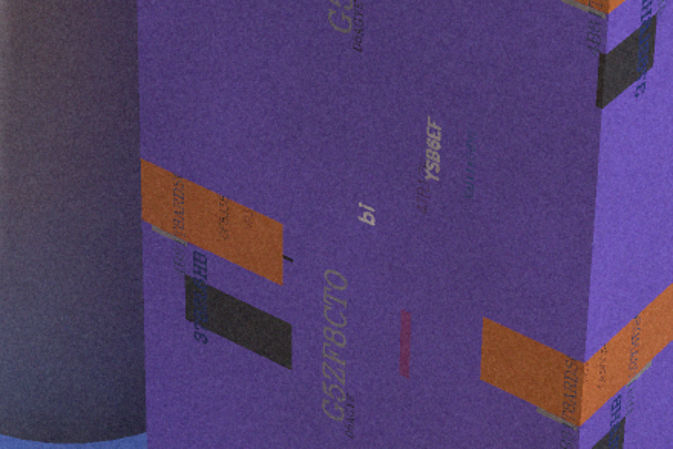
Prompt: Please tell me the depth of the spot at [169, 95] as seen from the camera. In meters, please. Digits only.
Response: 0.452

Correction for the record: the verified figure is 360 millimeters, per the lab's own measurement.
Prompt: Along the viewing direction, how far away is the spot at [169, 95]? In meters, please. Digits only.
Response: 0.36

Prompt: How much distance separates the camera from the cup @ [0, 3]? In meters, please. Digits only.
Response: 0.381

